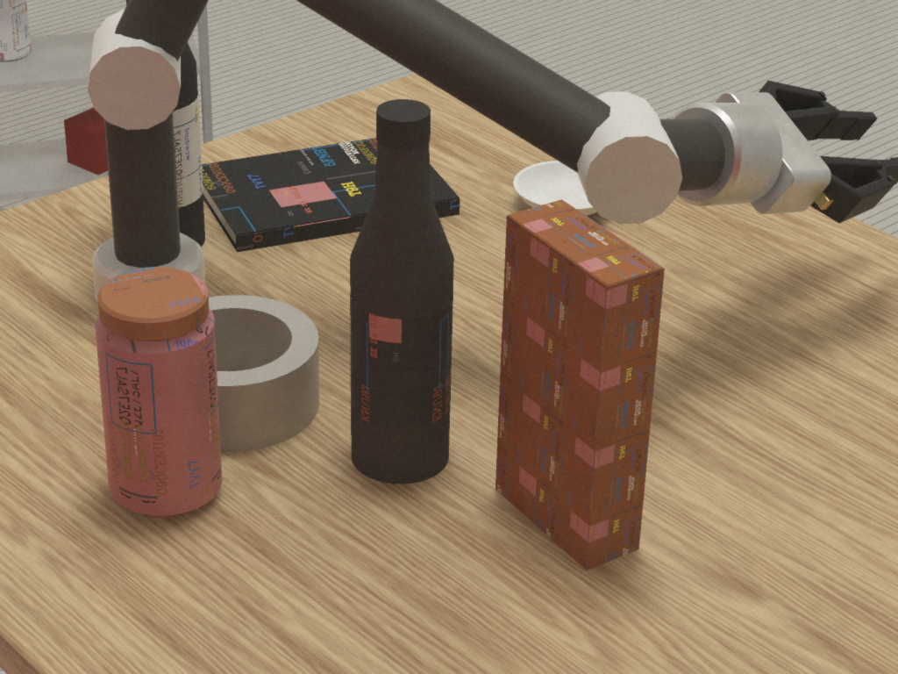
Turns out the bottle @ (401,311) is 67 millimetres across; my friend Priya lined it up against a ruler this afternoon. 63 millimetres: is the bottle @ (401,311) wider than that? yes
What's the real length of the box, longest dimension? 224 millimetres
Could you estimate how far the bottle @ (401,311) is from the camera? 1247 millimetres
